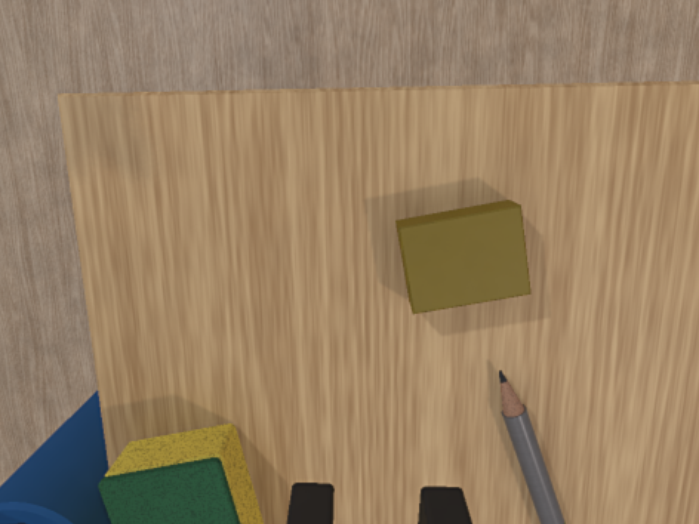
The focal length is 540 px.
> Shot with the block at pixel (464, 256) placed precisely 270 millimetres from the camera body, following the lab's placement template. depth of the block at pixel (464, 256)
The answer is 270 millimetres.
